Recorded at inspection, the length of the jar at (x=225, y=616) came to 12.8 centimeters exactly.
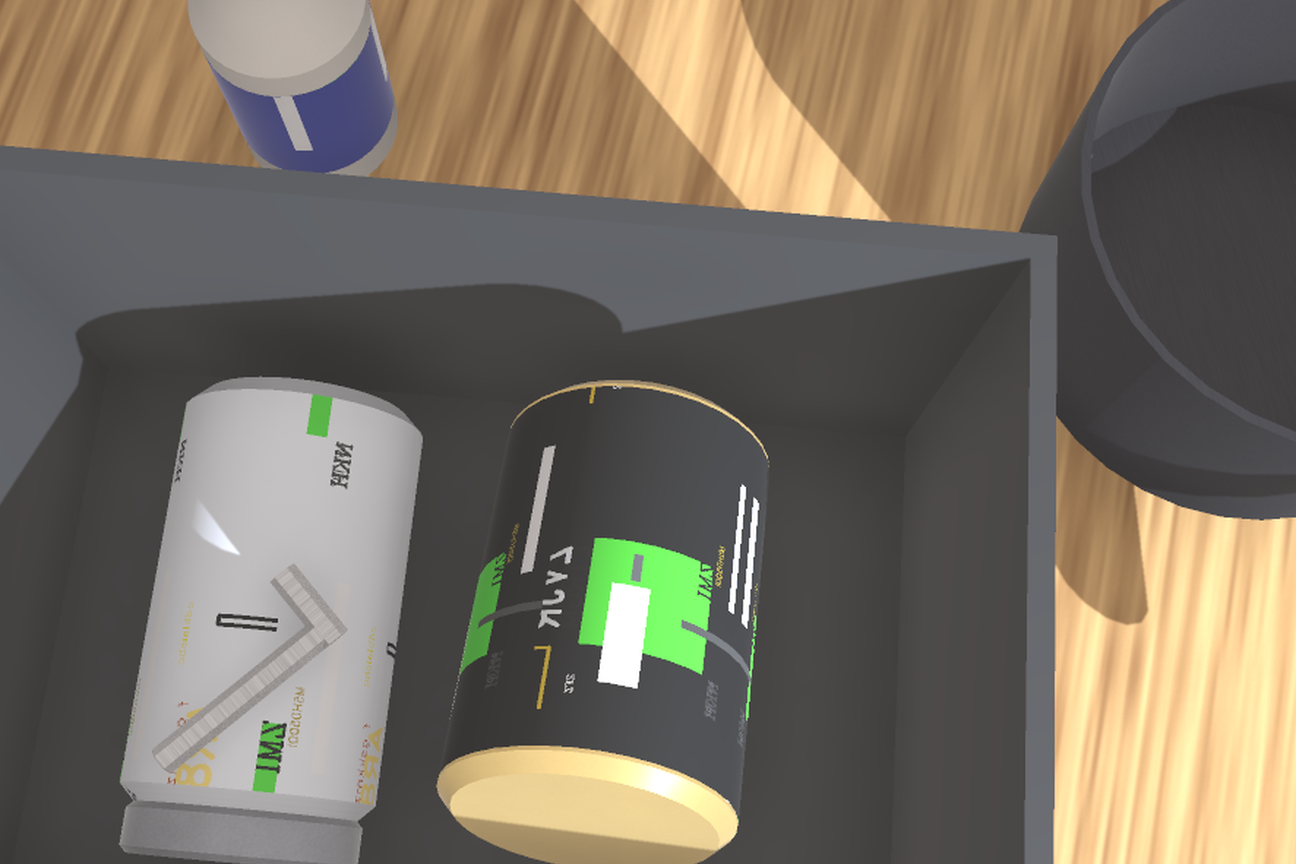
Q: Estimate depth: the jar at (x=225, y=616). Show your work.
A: Real size ≈ 12.8 cm (from the question)
Opposite edges: (238, 863), (301, 379)
Size in the image = √((301 − 238)² + (863 − 379)²) = 488 px
Focal length ≈ 1540 px
Distance from the camera = focal length × real size / size in the image = 1540 × 12.8 / 488 = 40.4 cm
